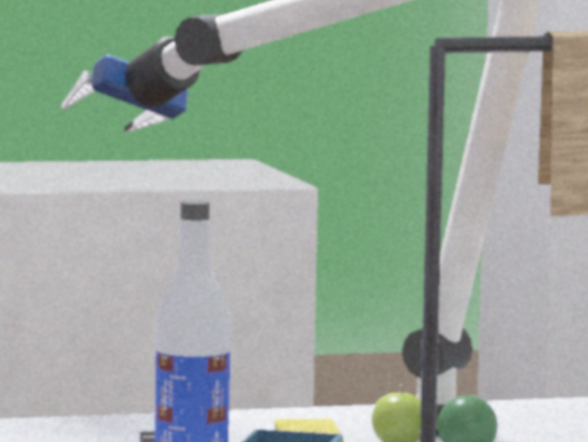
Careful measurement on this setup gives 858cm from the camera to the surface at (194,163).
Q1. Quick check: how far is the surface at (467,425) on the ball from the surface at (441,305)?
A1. 24cm

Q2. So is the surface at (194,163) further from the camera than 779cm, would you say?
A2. yep

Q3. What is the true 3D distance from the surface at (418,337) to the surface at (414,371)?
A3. 6cm

